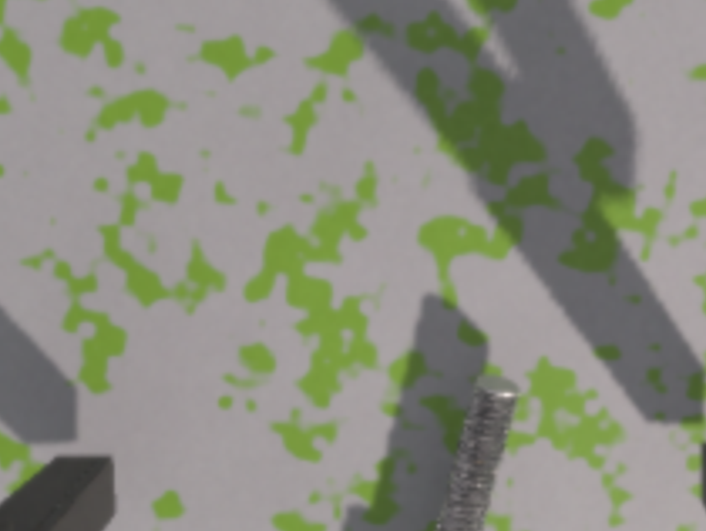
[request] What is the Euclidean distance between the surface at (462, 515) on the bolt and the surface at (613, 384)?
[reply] 3.3 cm.
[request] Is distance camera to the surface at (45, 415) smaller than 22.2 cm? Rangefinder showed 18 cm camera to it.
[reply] Yep.
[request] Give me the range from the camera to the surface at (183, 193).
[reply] 16.8 cm.
